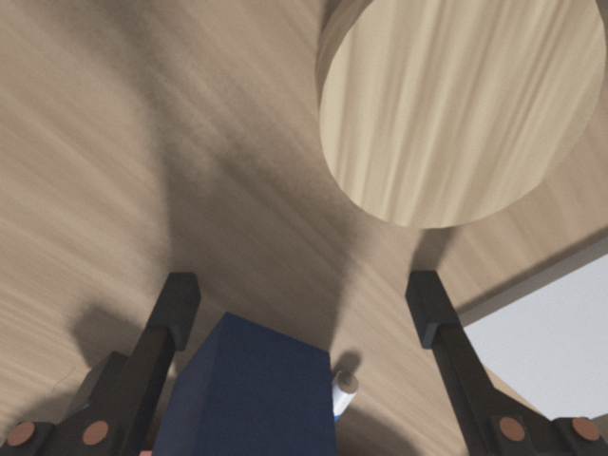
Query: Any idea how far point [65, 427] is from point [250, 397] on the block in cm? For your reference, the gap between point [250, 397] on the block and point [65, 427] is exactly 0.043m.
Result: 4.3
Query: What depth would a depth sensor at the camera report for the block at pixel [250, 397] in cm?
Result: 9.4
